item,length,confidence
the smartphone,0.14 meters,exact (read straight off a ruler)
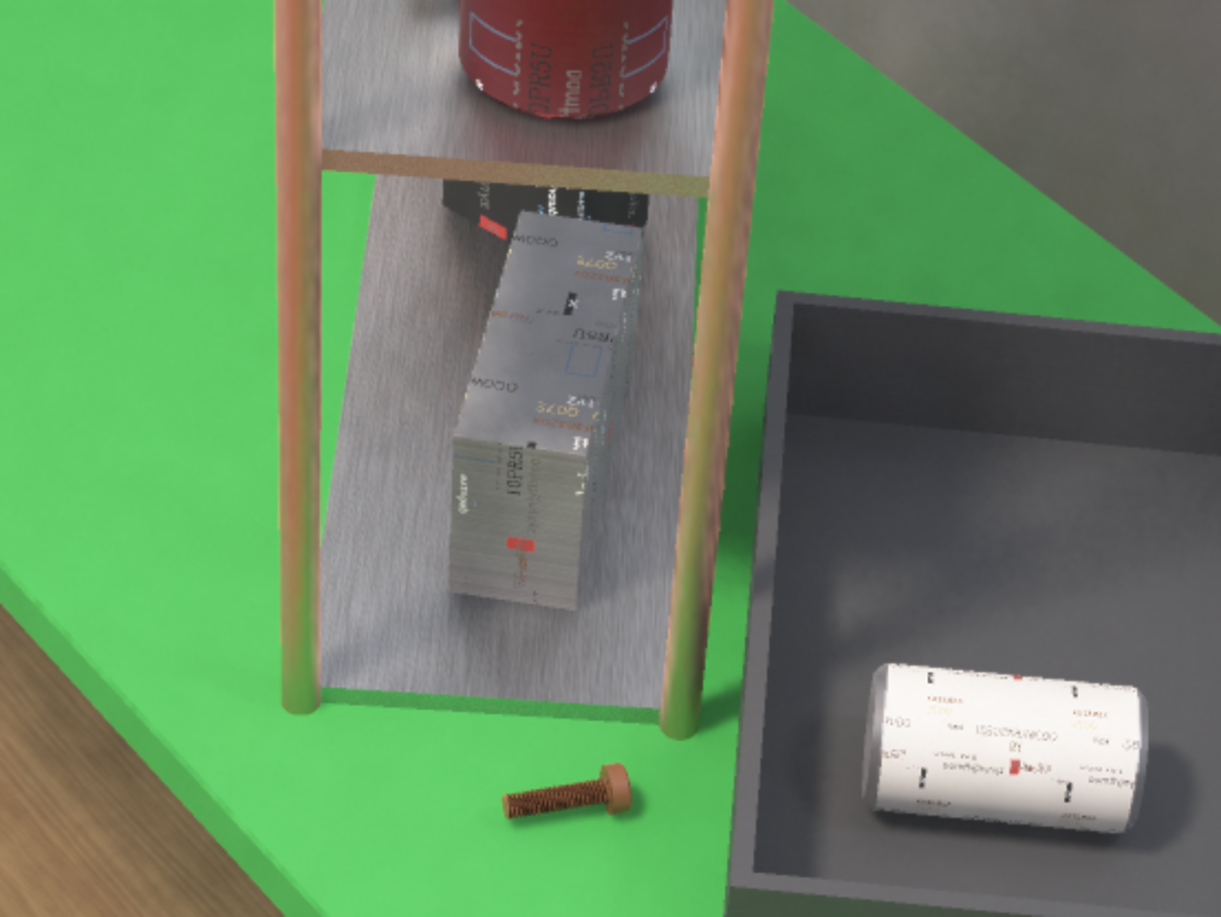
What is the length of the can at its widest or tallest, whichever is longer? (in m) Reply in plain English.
It's about 0.12 meters long.
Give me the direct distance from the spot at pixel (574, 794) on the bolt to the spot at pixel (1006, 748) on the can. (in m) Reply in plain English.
Around 0.19 meters, point to point.
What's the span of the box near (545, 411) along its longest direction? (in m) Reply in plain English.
Maybe 0.2 meters.
